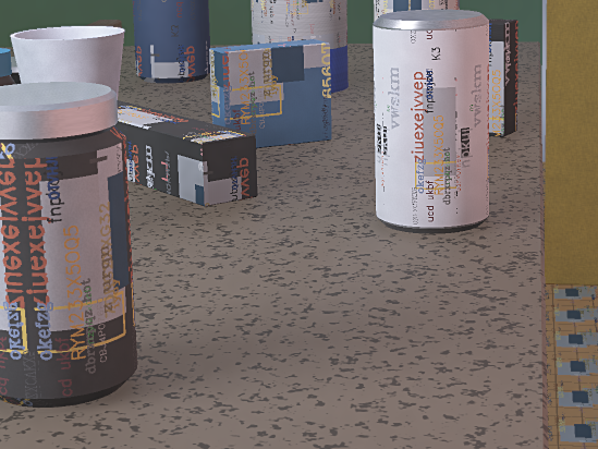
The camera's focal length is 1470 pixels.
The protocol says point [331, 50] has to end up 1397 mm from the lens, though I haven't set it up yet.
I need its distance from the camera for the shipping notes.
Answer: 1324 mm
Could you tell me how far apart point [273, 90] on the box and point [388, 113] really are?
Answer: 267 mm
